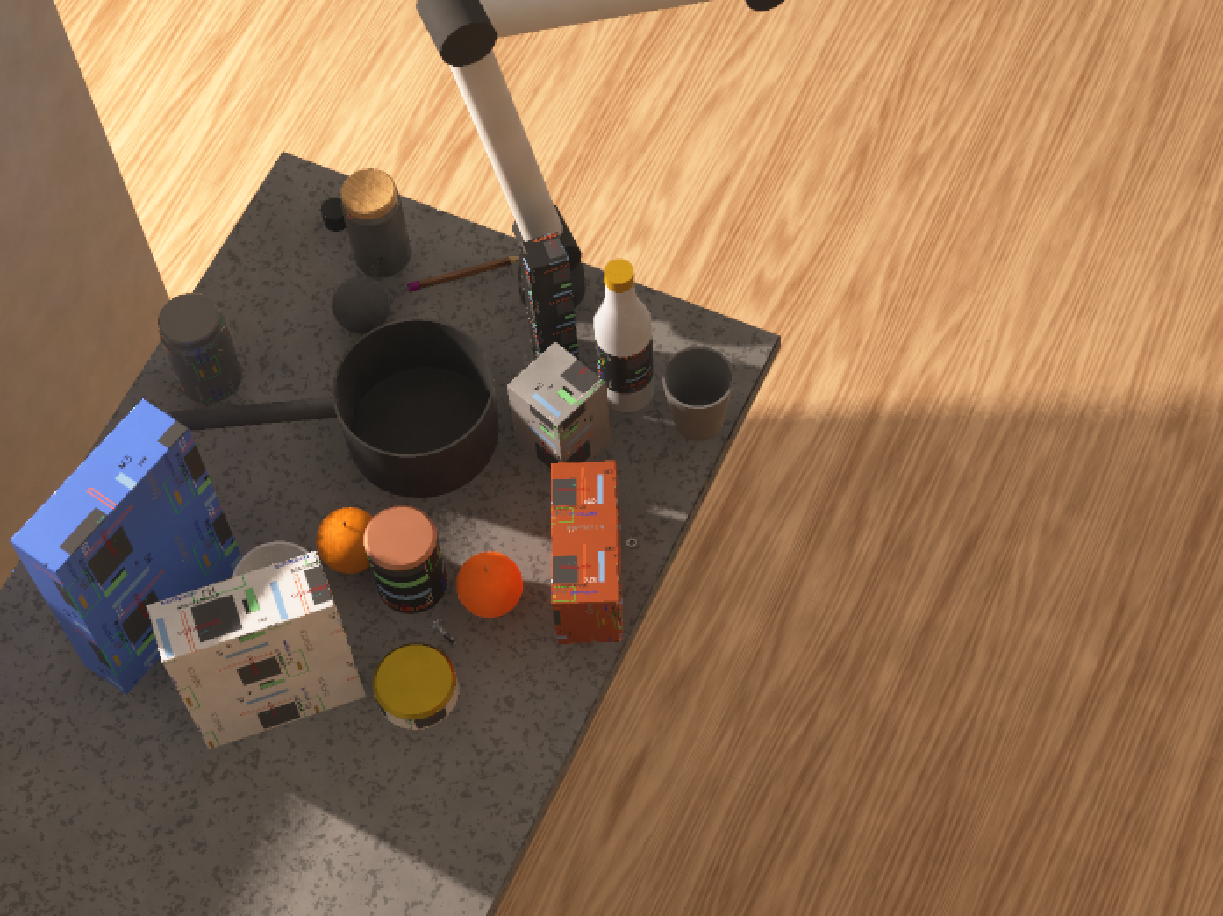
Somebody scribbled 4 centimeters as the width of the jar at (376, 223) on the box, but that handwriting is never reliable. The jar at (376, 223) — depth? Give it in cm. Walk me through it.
Physical size ≈ 6.1 cm
Opposite edges: (348, 229), (403, 216)
Apparent size = sqrt((403 - 348)^2 + (229 - 216)^2) = 57 px
Focal length ≈ 2320 px
Depth = focal length * physical size / apparent size = 2320 * 6.1 / 57 = 248.3 cm
